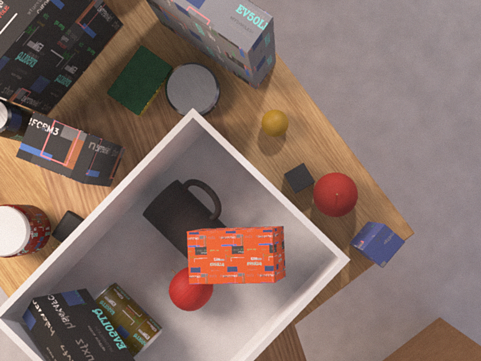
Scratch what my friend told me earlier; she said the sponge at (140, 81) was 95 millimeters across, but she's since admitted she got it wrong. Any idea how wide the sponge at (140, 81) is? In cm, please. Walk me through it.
Distance ≈ 121.0 cm
Opposite edges: (124, 69), (157, 93)
Size in the image = √((157 − 124)² + (93 − 69)²) = 41 px
Focal length ≈ 770 px
Actual size = distance × size in the image / focal length = 121.0 × 41 / 770 = 6.4 cm
